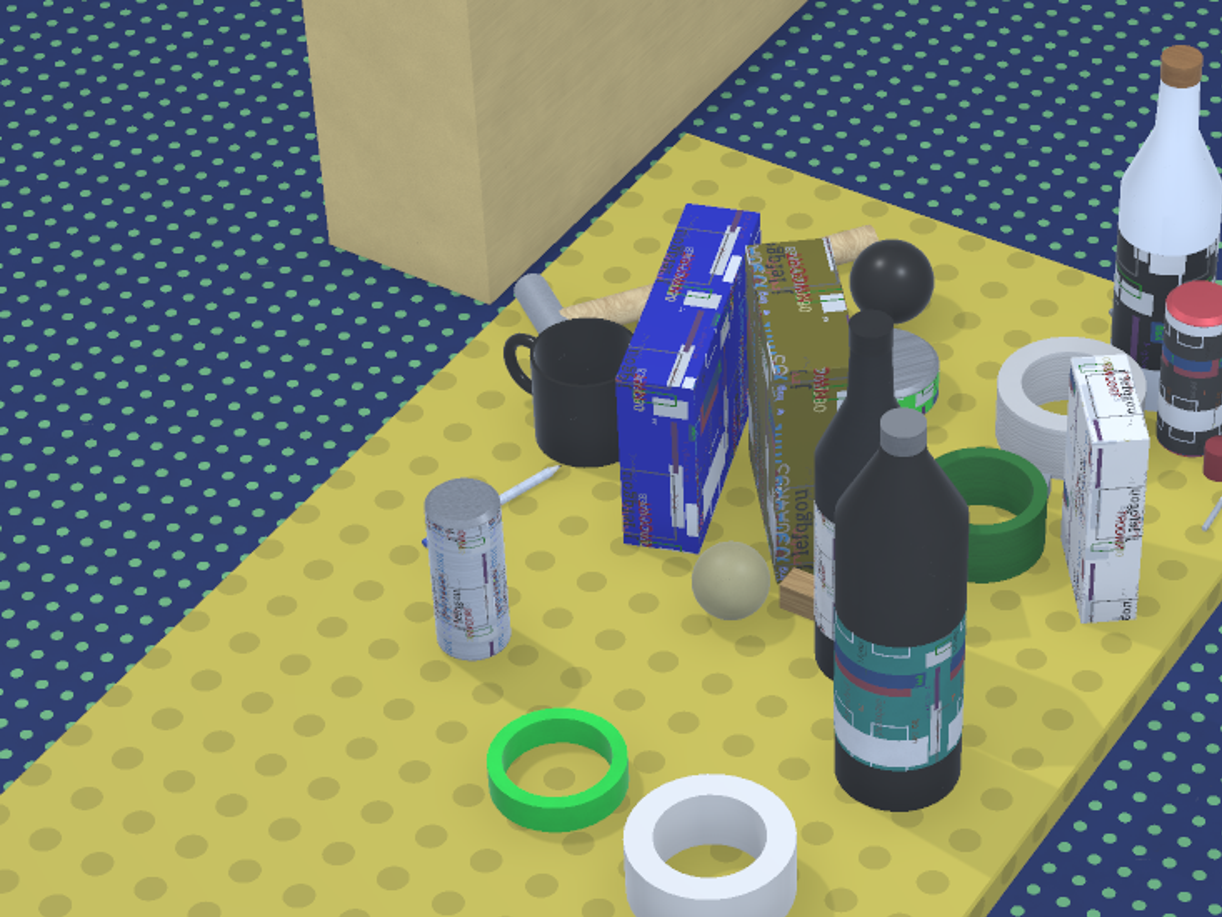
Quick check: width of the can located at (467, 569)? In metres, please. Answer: Something like 0.05 m.
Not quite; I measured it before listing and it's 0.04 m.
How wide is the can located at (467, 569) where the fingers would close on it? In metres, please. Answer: 0.04 m
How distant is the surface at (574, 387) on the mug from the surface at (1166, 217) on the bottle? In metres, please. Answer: I get 0.36 m.
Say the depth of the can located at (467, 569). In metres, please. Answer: 2.05 m.
